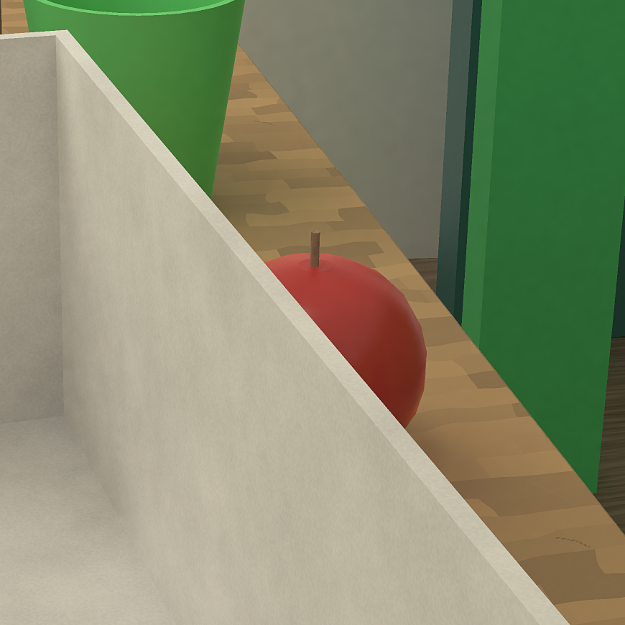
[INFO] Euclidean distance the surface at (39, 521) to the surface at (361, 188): 233.2 centimeters.
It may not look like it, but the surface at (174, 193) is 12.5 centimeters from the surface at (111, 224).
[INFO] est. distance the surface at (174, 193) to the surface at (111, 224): 12.5 centimeters.
